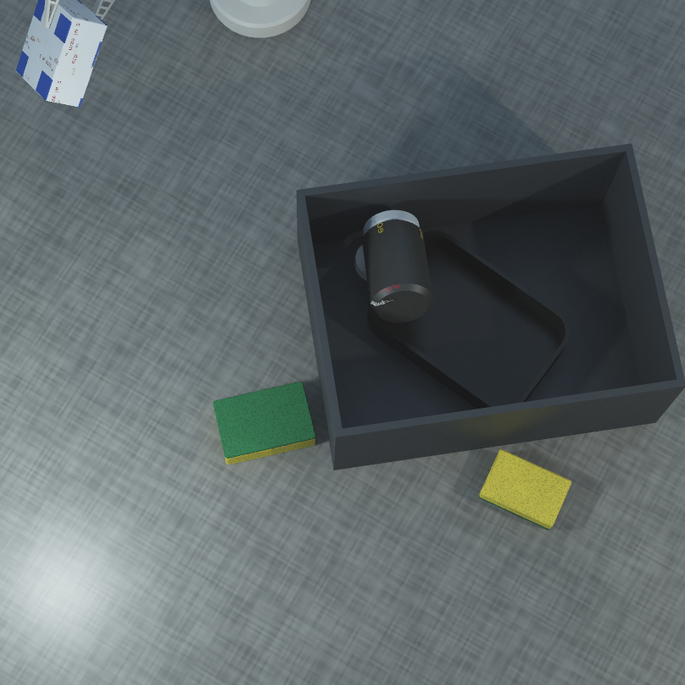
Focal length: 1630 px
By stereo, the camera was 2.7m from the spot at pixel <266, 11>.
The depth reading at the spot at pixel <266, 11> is 2.7m.
